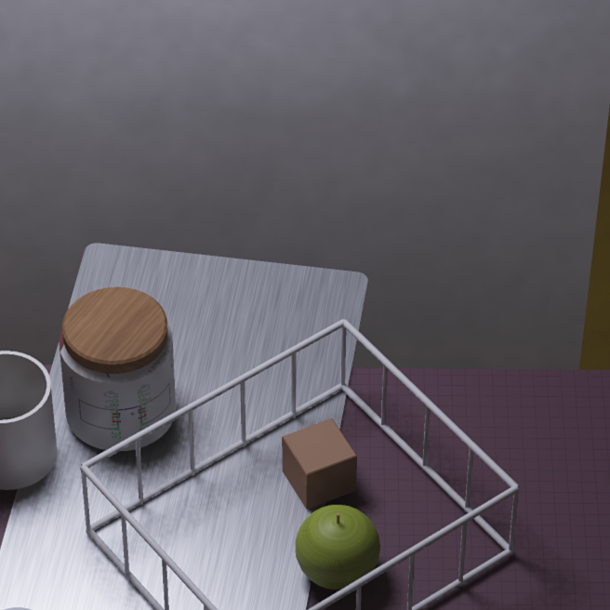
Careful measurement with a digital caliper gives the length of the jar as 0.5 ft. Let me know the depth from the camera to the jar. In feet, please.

8.9

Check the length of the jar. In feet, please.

0.5

